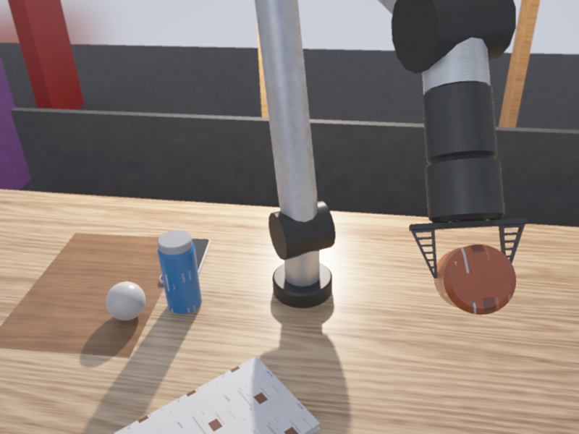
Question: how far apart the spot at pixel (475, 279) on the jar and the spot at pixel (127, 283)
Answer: Roughly 65.7 centimetres.

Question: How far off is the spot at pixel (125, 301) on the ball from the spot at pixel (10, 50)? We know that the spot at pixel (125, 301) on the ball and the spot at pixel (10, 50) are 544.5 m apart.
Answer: That 544.5 m doesn't fit this picture. I'd estimate 544.5 centimetres.

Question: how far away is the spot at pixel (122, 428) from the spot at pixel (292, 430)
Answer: Roughly 23.6 centimetres.

